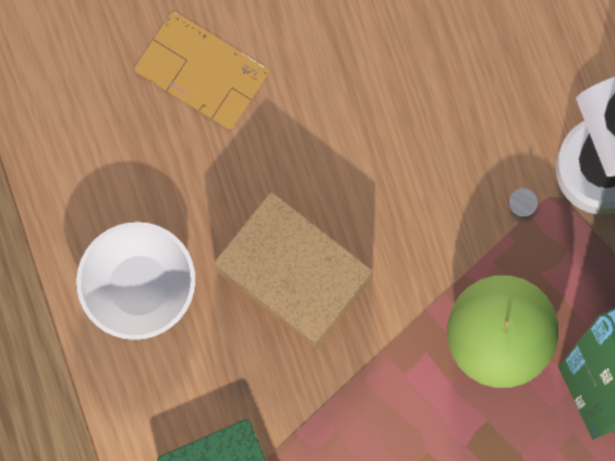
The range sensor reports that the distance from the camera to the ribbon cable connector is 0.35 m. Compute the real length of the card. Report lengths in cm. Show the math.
Distance from the camera ≈ 181.6 cm
Endpoints: (153, 40), (250, 100)
Apparent size = √((250 - 153)² + (100 - 40)²) = 114 px
Focal length ≈ 2450 px
Real size = distance from the camera · apparent size / focal length = 181.6 · 114 / 2450 = 8.4 cm
